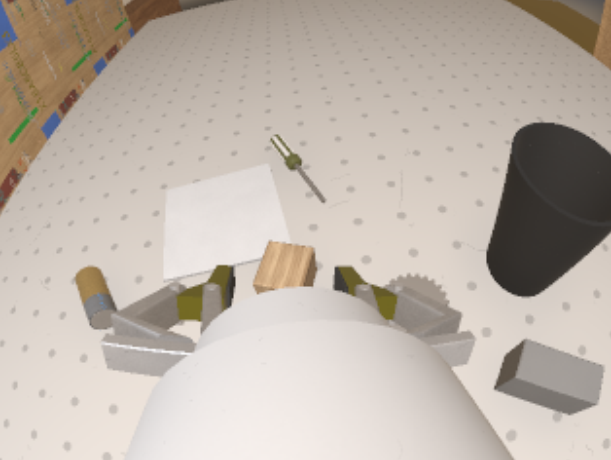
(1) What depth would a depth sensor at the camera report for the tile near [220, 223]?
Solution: Its depth is about 11.4 inches.
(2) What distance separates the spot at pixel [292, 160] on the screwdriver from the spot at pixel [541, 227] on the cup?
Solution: They're about 8.7 inches apart.
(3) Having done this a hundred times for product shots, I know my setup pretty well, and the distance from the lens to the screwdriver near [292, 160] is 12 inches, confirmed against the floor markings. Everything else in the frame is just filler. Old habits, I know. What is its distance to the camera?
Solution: 12 inches.
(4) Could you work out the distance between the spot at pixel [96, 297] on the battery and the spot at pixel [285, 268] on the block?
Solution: It comes to 5.7 inches.
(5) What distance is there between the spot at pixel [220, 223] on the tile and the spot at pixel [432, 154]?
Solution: It comes to 8.2 inches.
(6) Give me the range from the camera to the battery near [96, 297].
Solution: That's 8.6 inches.
